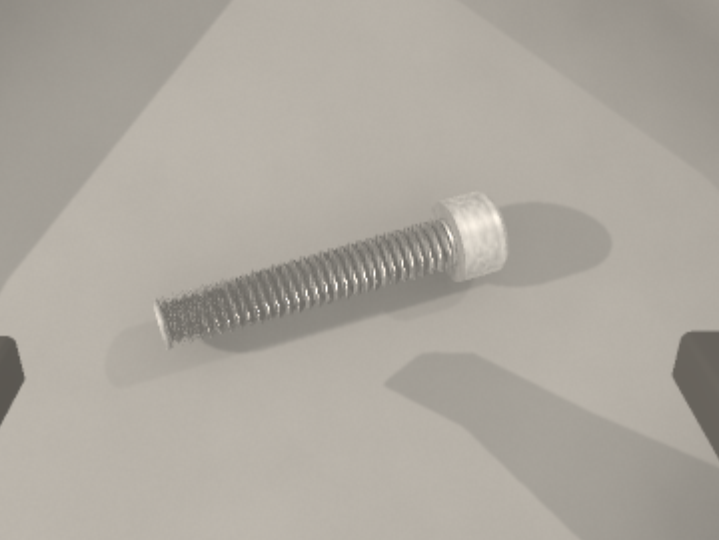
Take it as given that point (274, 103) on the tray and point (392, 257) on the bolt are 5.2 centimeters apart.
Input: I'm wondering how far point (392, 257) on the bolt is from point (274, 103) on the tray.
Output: 5.2 centimeters
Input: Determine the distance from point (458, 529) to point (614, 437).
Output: 4.6 centimeters
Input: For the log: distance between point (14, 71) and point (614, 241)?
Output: 15.6 centimeters
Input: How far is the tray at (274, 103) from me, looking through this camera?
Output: 21.2 centimeters
